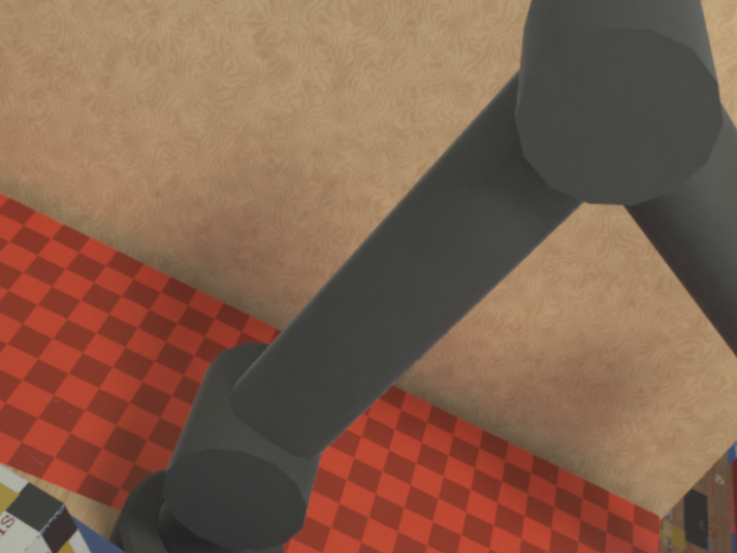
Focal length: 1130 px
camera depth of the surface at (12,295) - 81.2cm
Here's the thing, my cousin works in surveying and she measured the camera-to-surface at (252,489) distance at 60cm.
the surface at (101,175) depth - 87.8cm
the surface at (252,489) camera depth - 60cm
